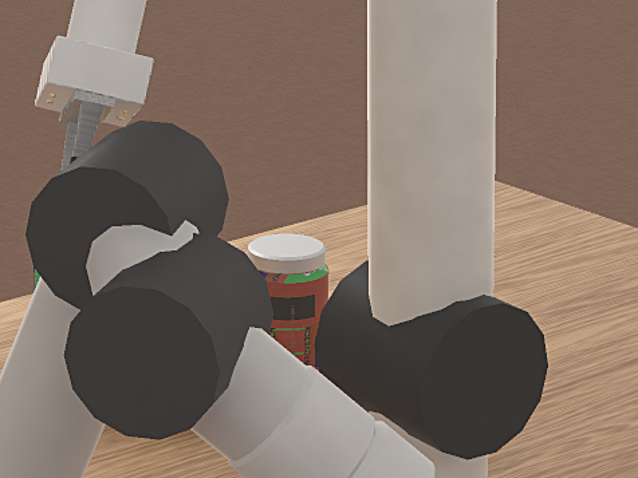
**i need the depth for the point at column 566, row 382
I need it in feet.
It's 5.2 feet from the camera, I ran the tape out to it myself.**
I'll go with the given 5.2 feet.

